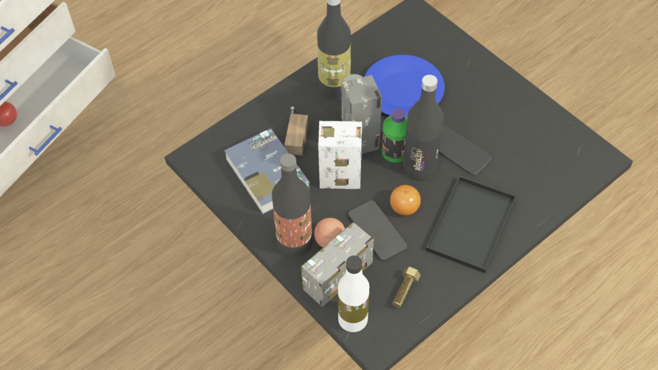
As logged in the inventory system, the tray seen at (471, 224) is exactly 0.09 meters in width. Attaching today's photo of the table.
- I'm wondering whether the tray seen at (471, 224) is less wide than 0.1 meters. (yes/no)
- Yes.
